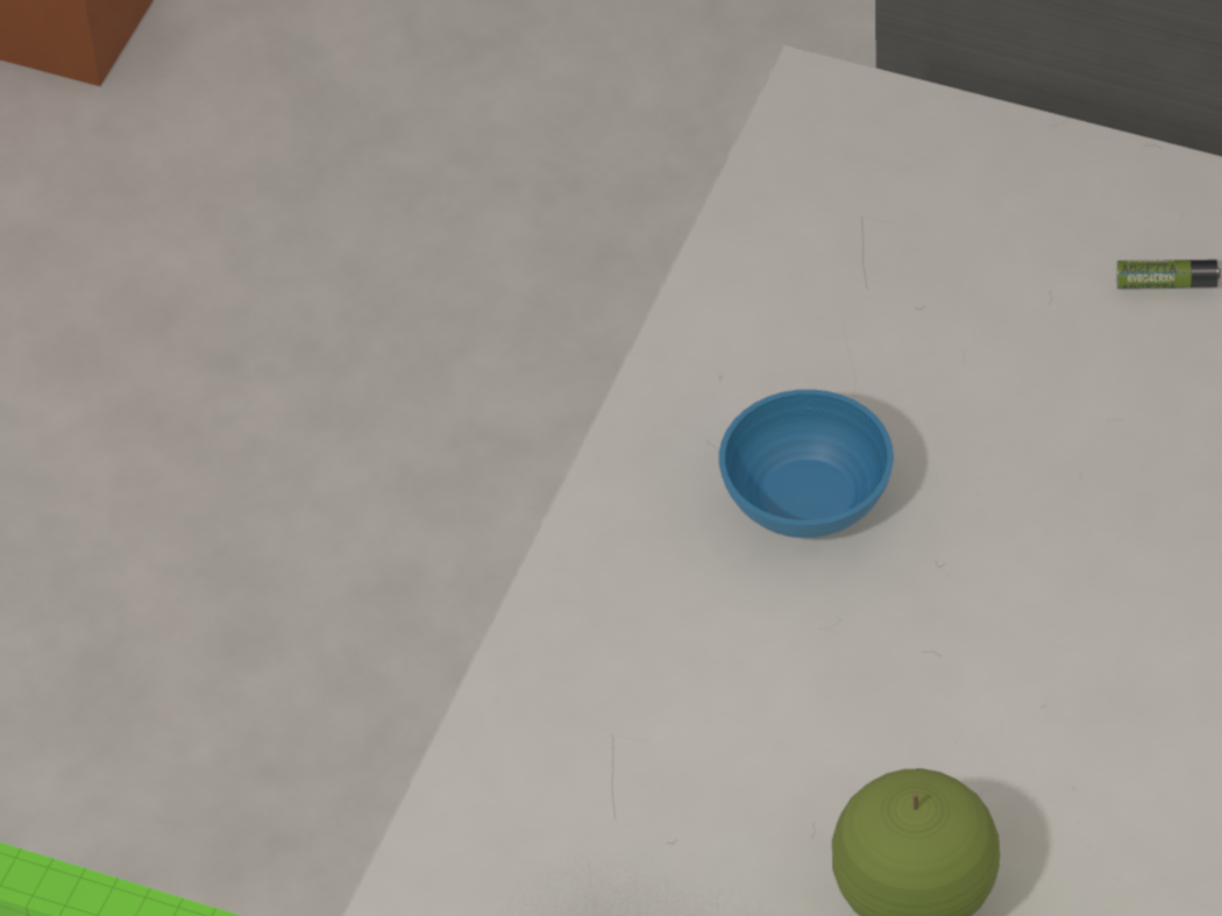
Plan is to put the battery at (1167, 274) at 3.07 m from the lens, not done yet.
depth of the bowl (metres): 2.5
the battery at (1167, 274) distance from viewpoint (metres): 2.56
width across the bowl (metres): 0.08
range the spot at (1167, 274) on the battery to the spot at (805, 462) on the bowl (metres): 0.21
